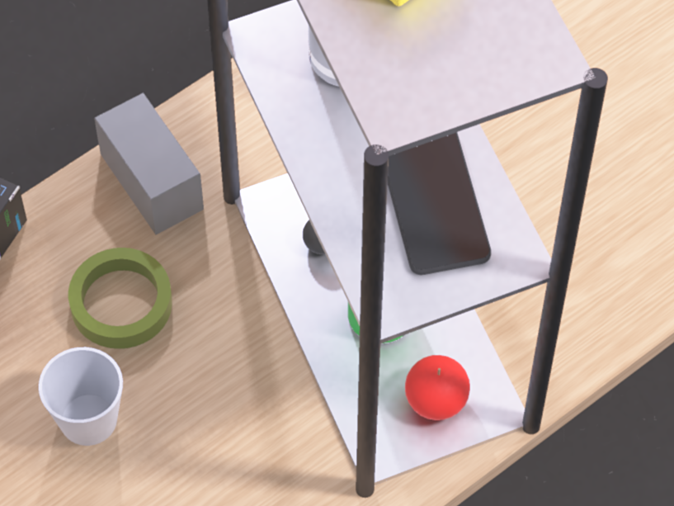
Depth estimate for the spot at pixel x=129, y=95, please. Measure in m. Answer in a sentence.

It's about 3.06 metres away.

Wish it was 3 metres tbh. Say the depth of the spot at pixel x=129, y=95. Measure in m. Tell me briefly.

Maybe 3.06 metres.

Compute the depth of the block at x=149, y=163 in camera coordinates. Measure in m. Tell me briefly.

Looks like 2.19 metres.

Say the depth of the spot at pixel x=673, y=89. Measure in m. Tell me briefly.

2.32 metres.

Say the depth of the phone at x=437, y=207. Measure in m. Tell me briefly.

1.89 metres, roughly.

